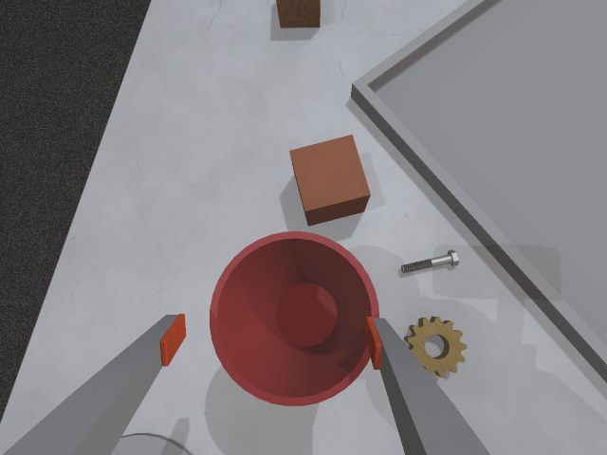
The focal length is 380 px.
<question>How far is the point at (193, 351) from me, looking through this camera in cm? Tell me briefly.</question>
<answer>The camera sees the point at (193, 351) at a depth of 25.5 centimetres.</answer>
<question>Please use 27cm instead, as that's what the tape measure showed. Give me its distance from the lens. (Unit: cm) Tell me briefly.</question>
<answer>Measured from the camera, the point at (193, 351) is 27 centimetres away.</answer>
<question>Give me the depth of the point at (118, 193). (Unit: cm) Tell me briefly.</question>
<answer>The distance from the camera to the point at (118, 193) is 29.9 centimetres.</answer>
